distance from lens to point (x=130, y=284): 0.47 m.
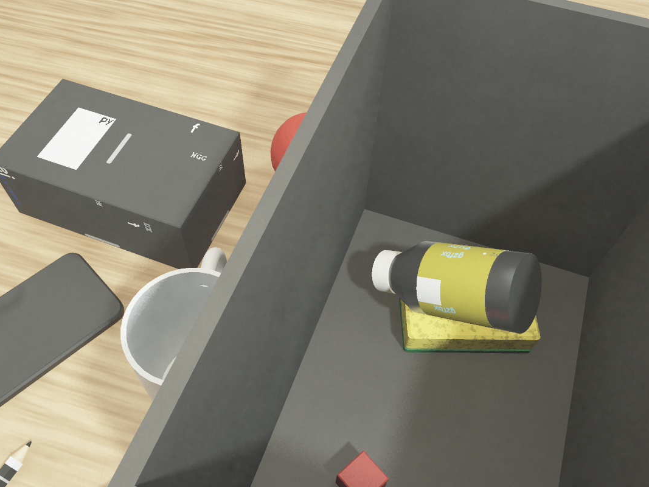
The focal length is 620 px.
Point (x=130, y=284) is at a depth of 0.47 m.
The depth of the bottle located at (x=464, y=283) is 0.38 m.
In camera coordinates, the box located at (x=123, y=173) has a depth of 0.45 m.
